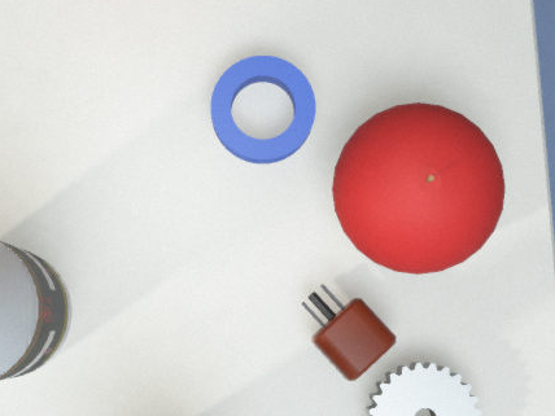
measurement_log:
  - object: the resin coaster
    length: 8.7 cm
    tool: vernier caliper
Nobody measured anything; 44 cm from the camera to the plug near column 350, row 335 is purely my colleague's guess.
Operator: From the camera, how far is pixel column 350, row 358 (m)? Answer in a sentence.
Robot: Measured from the camera, pixel column 350, row 358 is 0.678 meters away.
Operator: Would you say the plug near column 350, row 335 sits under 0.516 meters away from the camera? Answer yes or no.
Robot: No
